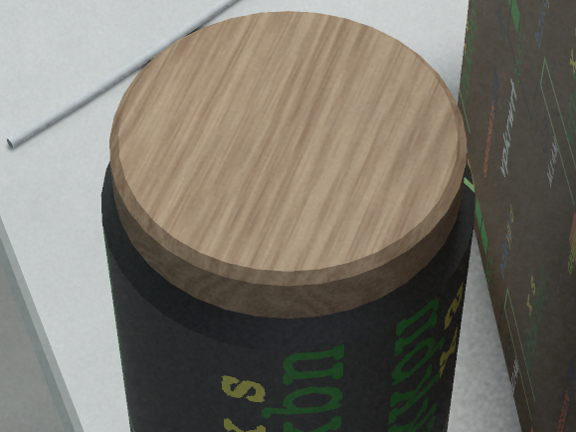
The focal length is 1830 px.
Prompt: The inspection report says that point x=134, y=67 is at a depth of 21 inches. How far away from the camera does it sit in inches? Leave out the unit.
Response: 21

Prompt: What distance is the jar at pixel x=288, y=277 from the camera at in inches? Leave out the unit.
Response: 13

